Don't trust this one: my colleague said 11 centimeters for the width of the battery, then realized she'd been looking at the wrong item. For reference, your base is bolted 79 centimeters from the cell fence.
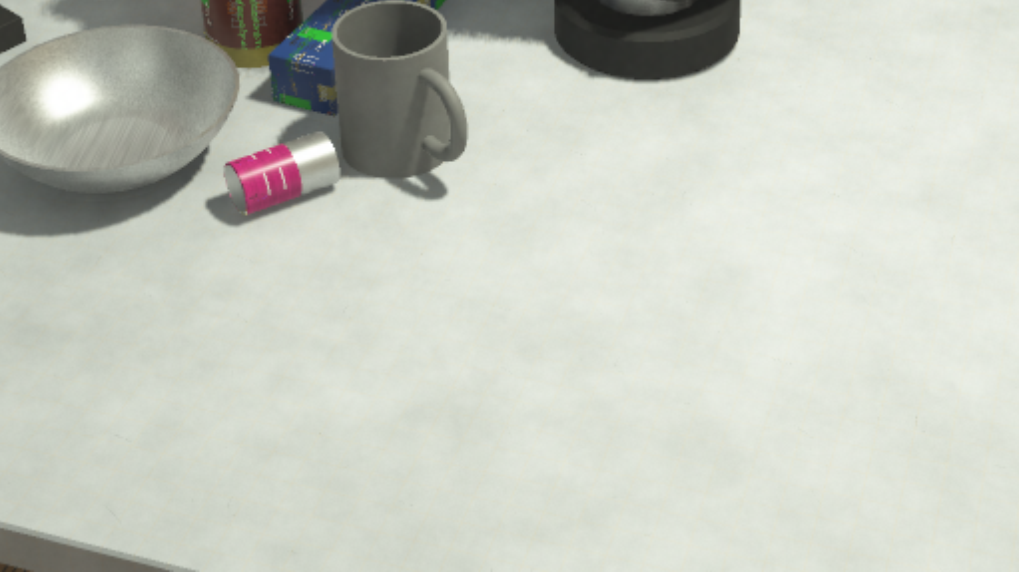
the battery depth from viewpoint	111 centimeters
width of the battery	3.2 centimeters
